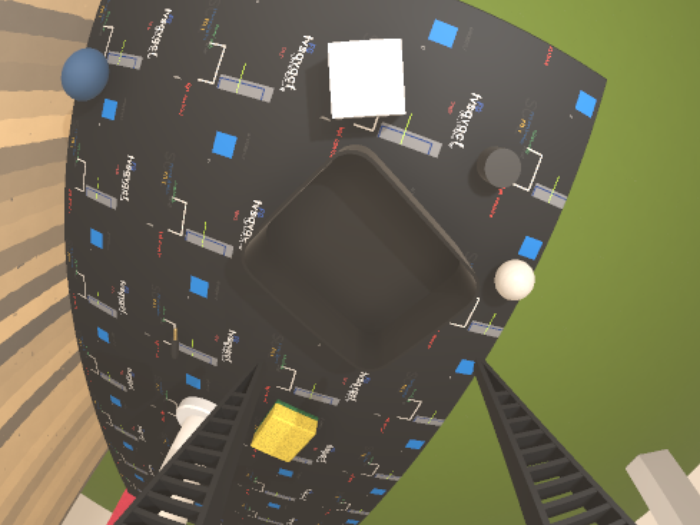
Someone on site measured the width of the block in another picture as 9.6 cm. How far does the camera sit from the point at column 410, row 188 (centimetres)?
29.2 cm
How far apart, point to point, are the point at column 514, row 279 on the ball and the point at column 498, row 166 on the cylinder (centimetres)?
10.4 cm
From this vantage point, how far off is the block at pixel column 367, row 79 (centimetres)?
22.1 cm
